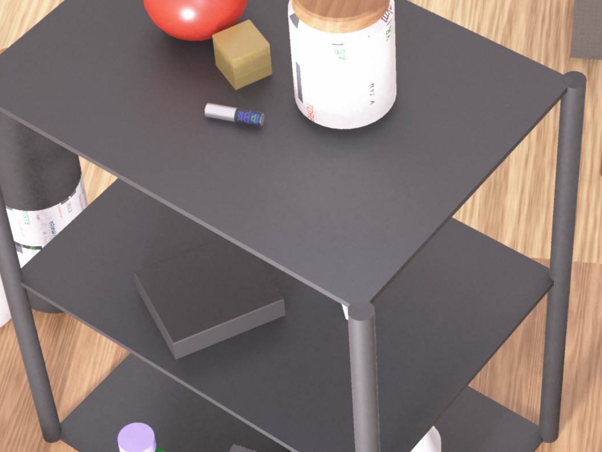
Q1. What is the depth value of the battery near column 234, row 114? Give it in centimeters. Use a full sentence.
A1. The scene depth at the battery near column 234, row 114 is 148 cm.

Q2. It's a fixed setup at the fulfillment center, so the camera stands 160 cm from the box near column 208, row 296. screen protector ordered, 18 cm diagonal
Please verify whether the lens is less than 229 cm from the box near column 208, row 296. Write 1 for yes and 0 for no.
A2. 1

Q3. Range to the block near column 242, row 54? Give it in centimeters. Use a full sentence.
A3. The depth of the block near column 242, row 54 is 144 cm.

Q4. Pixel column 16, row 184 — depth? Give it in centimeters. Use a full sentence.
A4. In camera coordinates, pixel column 16, row 184 has a depth of 178 cm.

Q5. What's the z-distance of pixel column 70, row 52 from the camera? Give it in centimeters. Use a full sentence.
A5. Along the camera's viewing axis, pixel column 70, row 52 is 150 cm out.

